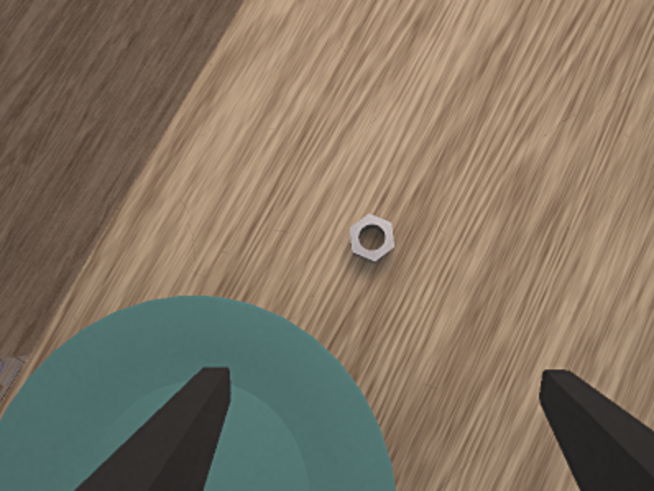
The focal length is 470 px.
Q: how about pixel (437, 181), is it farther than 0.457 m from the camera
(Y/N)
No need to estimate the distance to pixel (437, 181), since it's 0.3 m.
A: N
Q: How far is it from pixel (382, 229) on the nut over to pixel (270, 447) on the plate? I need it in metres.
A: 0.144
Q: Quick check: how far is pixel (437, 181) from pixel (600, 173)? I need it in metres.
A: 0.103
